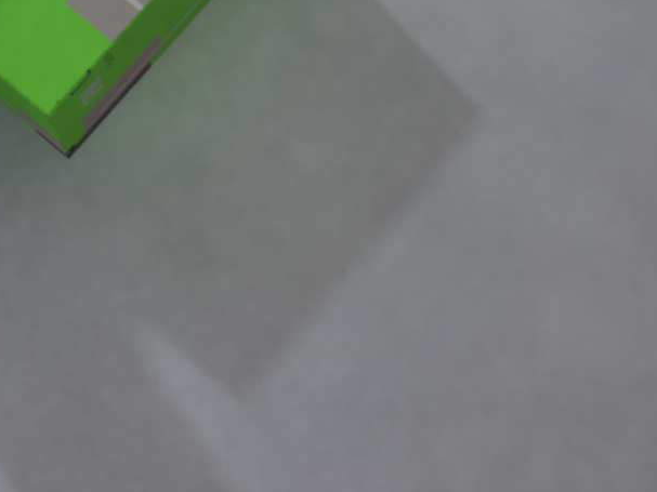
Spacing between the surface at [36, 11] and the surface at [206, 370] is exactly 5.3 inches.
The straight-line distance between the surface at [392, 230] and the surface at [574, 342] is 2.8 inches.
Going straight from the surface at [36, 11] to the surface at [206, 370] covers 5.3 inches.
